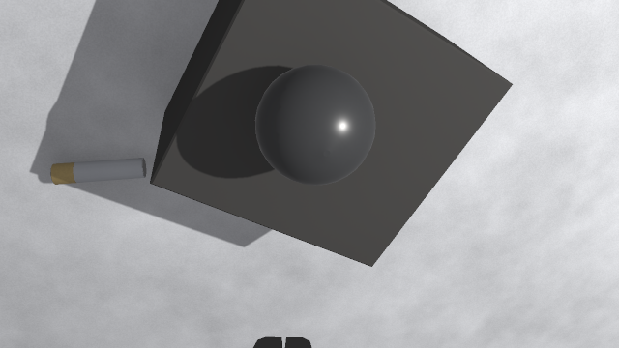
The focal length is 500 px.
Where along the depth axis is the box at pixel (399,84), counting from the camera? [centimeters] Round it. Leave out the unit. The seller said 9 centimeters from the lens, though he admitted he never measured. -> 19
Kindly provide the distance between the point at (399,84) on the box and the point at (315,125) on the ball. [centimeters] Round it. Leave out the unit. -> 5
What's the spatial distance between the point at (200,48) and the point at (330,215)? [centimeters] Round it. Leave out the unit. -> 9
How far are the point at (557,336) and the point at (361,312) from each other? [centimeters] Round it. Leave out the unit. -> 17
